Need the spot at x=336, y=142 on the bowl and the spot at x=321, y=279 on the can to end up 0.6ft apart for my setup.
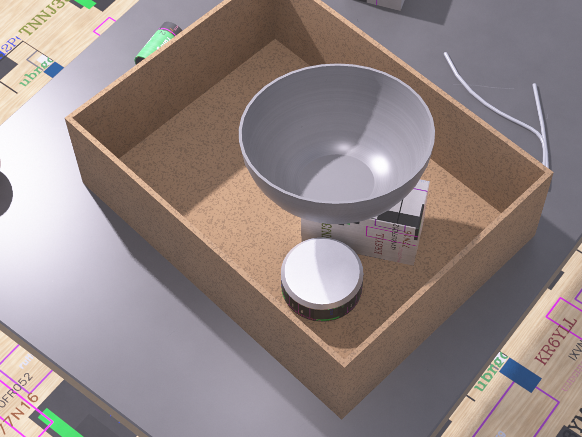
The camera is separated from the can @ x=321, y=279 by 4.1ft.
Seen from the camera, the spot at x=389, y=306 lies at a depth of 4.2ft.
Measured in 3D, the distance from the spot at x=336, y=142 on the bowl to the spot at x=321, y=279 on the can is 0.5ft.
